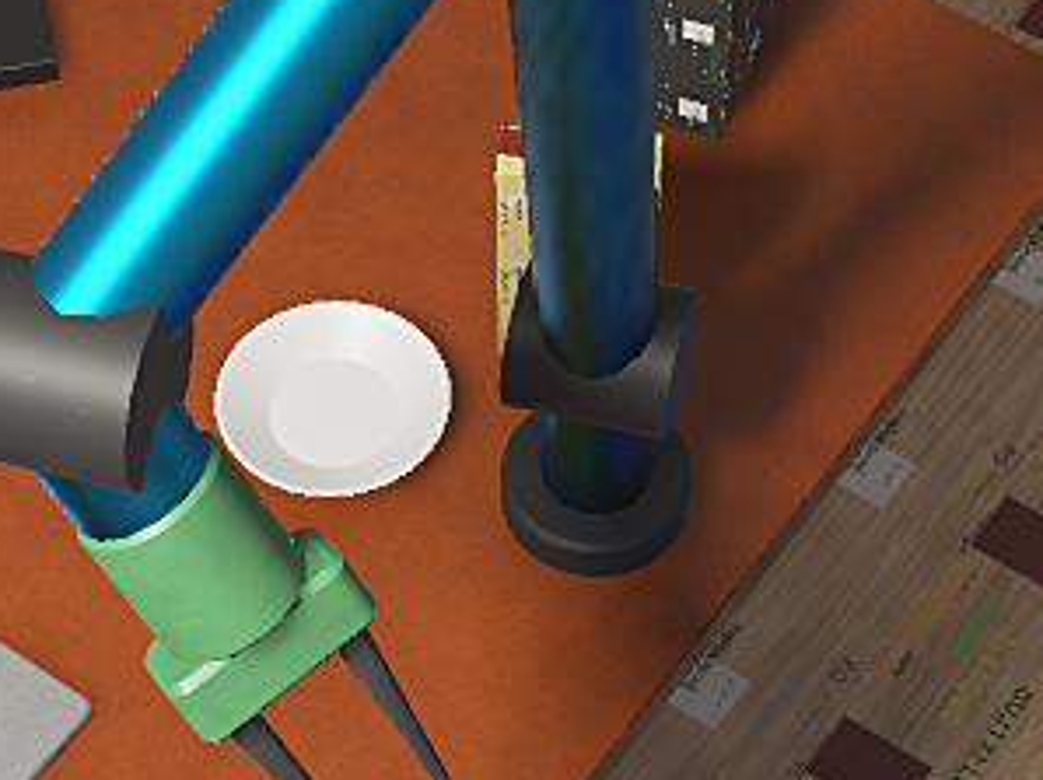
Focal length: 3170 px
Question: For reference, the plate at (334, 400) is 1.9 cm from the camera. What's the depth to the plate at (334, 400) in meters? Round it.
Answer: It looks closer to 1.9 m, so I'd double-check that 1.9 cm.

